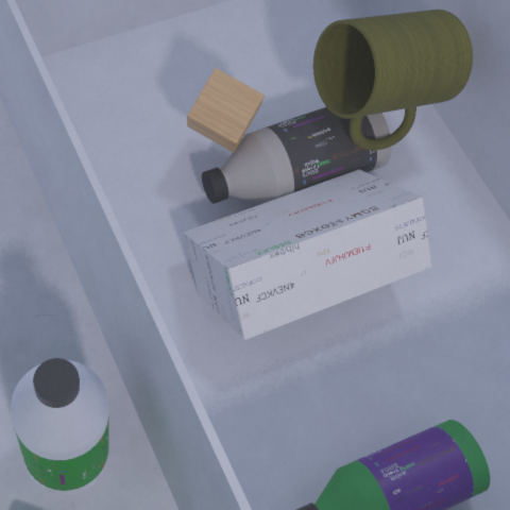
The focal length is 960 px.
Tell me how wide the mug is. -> About 12.9 cm
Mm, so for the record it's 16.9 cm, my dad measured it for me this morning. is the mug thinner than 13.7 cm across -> No
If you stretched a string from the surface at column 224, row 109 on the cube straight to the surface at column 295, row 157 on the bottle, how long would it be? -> About 10.3 cm
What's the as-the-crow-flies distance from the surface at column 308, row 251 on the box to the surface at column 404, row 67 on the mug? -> About 22.6 cm
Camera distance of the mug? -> About 102 cm
